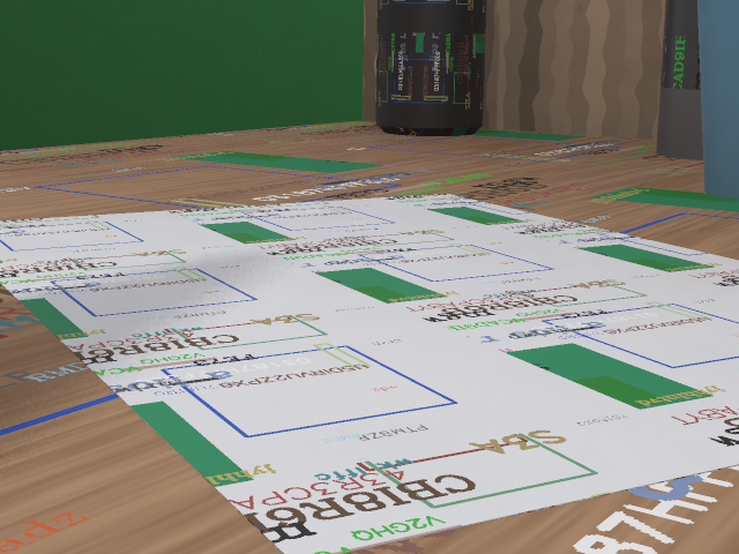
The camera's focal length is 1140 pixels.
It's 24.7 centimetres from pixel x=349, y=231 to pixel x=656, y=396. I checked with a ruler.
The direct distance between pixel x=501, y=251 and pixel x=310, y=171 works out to 29.1 centimetres.
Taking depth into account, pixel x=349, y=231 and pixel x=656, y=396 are 24.7 centimetres apart.
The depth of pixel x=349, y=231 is 50.3 centimetres.
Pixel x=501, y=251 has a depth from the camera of 46.1 centimetres.
